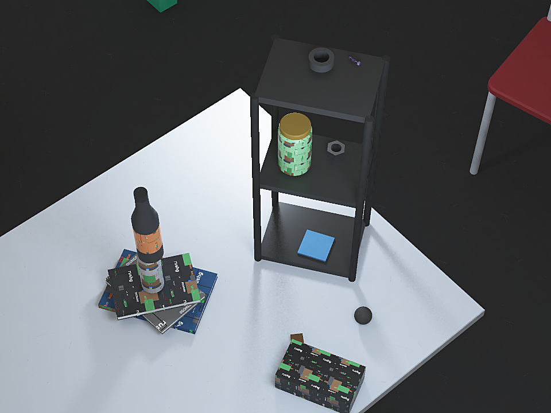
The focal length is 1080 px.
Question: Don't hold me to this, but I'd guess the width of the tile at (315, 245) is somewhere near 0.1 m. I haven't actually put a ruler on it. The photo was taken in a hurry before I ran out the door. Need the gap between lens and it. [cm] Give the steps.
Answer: True size ≈ 7.3 cm
Opposite edges: (302, 241), (330, 249)
Size in the image = sqrt((330 - 302)^2 + (249 - 241)^2) = 29 px
Distance = focal length * true size / size in the image = 1080 * 7.3 / 29 = 271.9 cm
